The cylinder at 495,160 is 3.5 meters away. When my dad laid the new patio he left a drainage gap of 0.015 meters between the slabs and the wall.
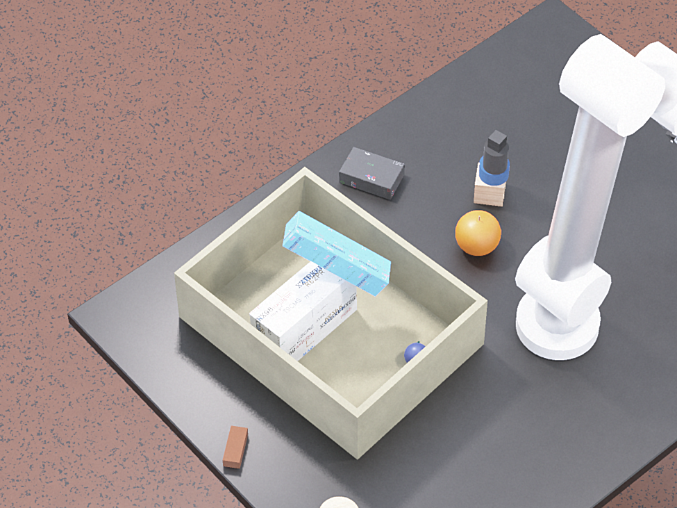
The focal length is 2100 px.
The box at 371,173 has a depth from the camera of 3.6 meters.
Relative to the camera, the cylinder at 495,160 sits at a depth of 3.5 meters.
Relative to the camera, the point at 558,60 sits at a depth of 3.79 meters.
